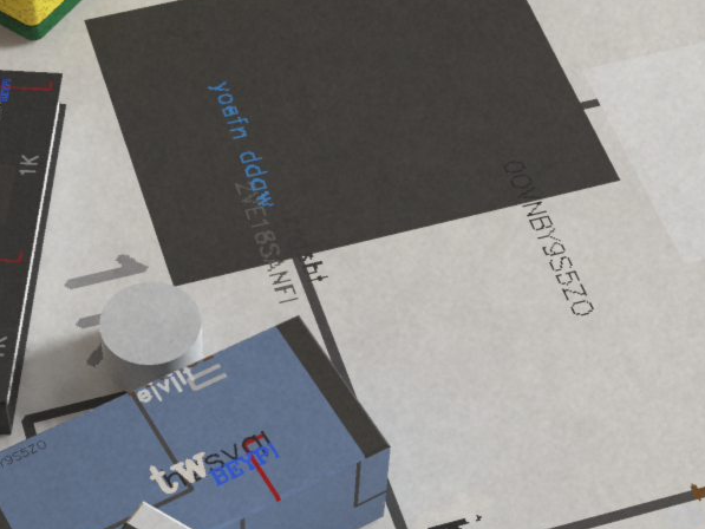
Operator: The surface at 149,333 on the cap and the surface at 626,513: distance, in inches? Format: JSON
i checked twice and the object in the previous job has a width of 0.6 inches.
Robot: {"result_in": 5.5}
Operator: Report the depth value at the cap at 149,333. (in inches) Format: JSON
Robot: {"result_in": 21.5}
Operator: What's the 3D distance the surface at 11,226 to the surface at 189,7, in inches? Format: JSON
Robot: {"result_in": 4.5}
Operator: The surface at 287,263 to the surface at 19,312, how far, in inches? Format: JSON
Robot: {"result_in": 3.2}
